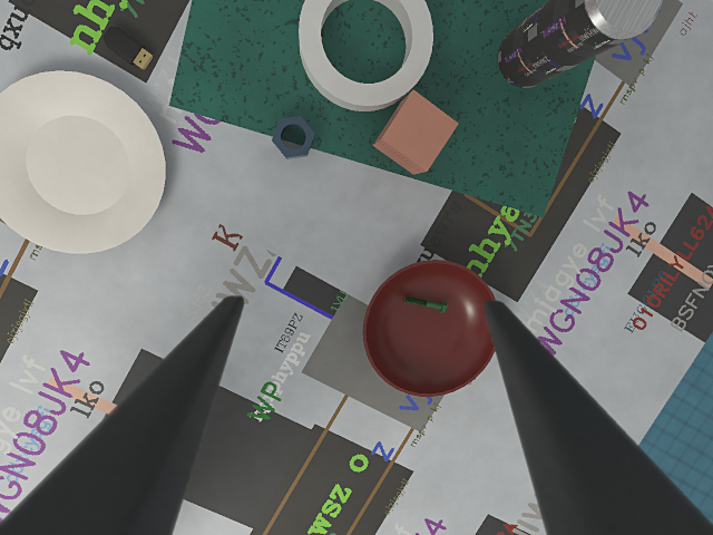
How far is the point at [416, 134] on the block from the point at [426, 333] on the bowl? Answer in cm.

18.8 cm

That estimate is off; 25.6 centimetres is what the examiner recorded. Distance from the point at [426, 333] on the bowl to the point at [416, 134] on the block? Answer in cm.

25.6 cm

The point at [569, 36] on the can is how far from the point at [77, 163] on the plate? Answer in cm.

53.4 cm

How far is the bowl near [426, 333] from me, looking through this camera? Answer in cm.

58.6 cm

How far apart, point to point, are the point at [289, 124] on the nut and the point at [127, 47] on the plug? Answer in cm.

19.3 cm

